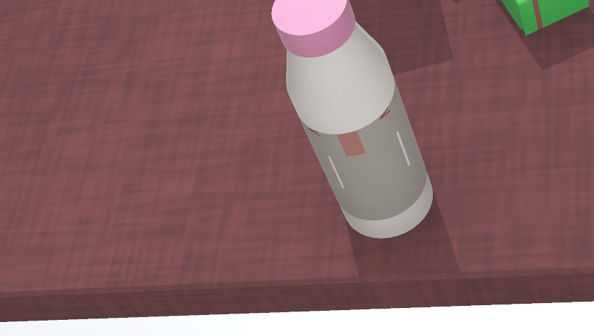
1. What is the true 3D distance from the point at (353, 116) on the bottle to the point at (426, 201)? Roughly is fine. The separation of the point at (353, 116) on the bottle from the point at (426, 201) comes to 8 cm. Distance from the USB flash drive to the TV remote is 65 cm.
8 cm
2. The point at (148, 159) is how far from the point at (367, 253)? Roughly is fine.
about 13 cm
